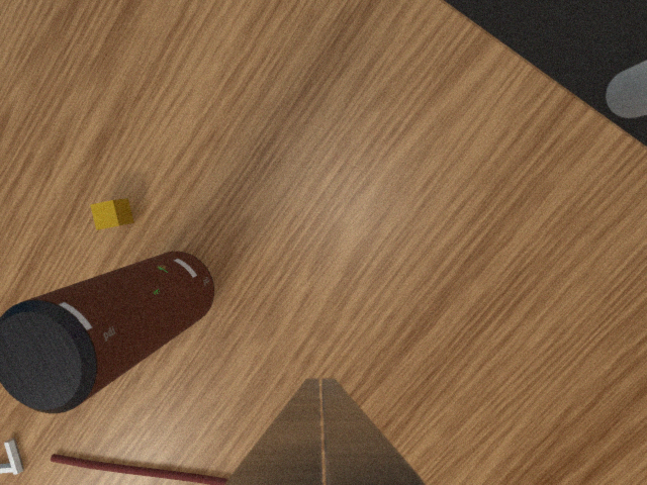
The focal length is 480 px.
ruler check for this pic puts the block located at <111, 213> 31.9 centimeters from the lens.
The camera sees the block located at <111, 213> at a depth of 31.9 centimeters.
